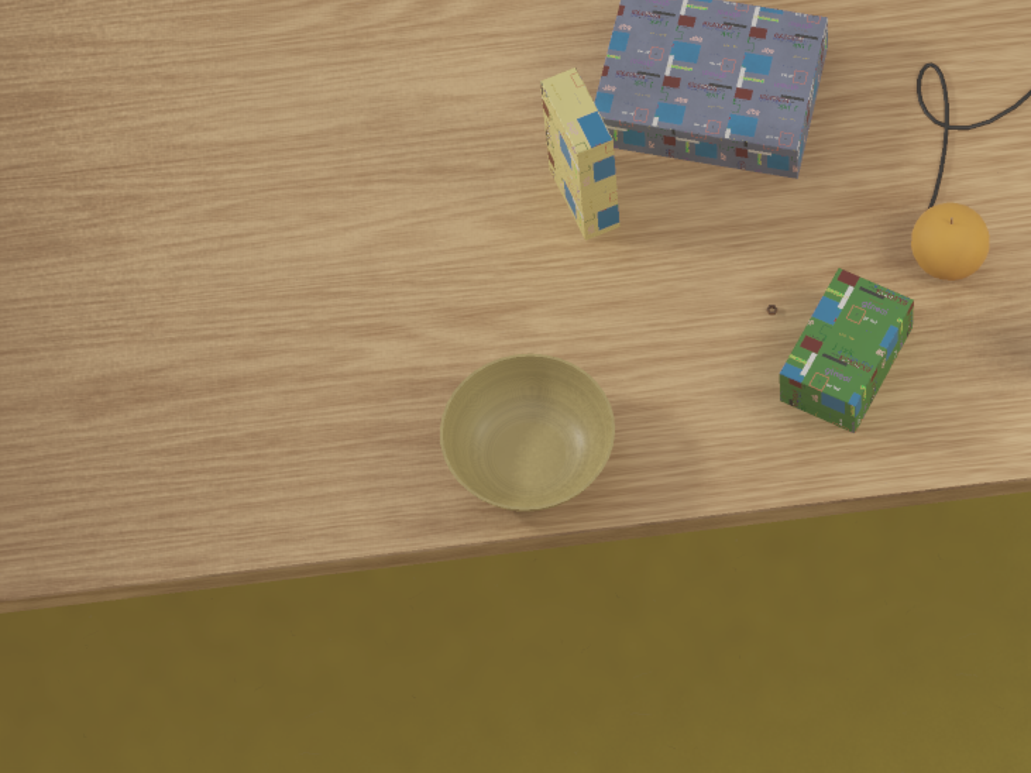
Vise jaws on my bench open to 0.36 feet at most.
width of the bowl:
0.6 feet
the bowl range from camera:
13.9 feet
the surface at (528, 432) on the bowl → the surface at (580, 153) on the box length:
0.9 feet
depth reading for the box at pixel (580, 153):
13.8 feet
